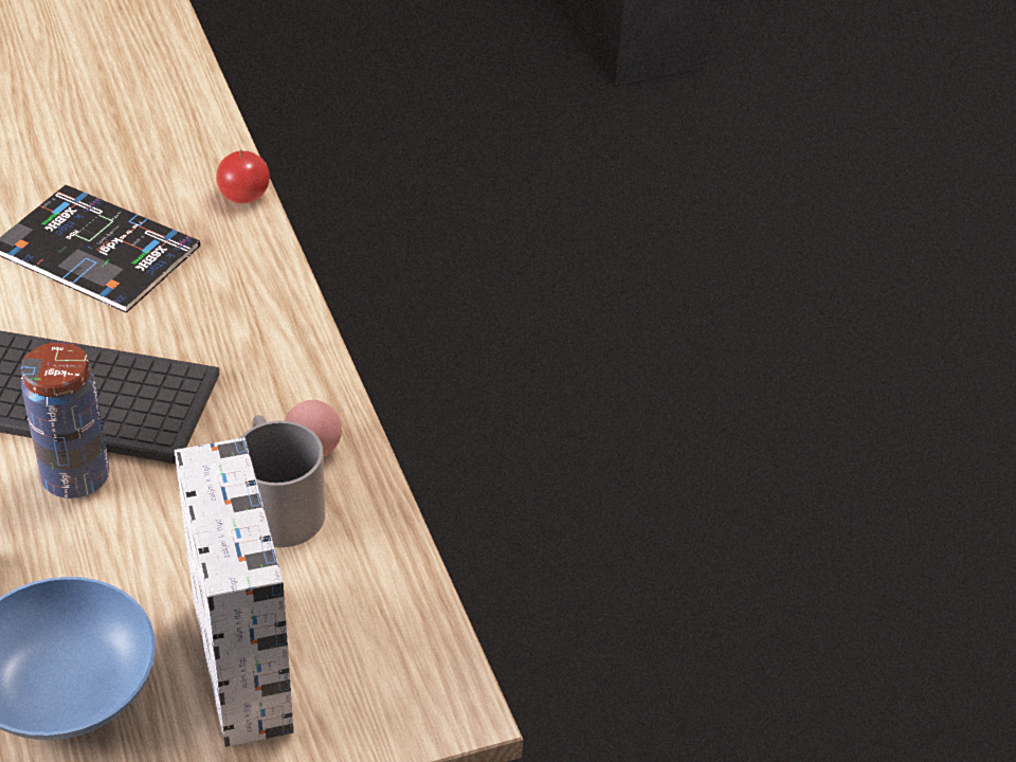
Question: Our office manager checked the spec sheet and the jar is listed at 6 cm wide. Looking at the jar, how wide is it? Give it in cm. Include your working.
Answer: True size = 6.0 cm (as stated)
Answer: 6.0 cm
